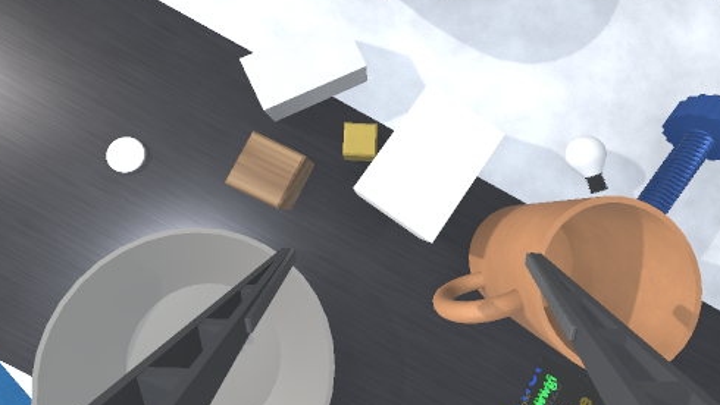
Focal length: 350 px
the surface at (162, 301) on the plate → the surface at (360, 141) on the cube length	6.4 inches
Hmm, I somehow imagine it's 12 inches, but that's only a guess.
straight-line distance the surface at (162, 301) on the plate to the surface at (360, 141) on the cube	6.4 inches
